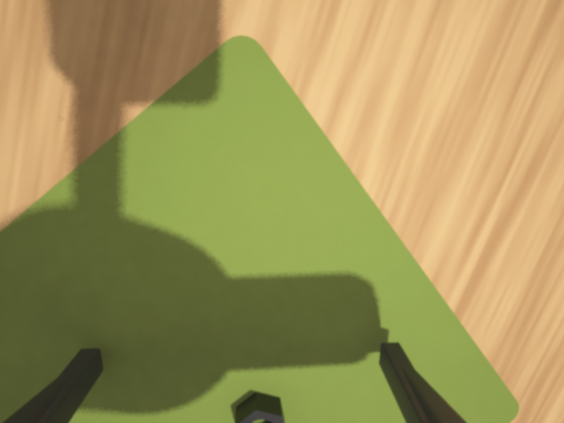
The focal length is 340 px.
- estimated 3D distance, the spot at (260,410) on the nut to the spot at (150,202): 9.1 centimeters
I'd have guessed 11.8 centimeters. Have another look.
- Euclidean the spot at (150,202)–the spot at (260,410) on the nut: 9.1 centimeters
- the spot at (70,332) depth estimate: 13.2 centimeters
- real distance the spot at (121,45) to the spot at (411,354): 16.2 centimeters
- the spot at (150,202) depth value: 12.2 centimeters
